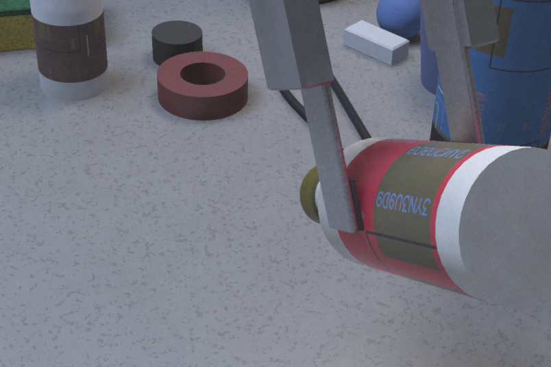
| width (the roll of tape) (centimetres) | 6.2 |
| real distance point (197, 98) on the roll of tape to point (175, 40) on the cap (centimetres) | 7.8 |
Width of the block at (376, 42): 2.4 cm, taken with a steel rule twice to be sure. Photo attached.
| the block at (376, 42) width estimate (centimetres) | 2.4 |
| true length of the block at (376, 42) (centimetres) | 5.3 |
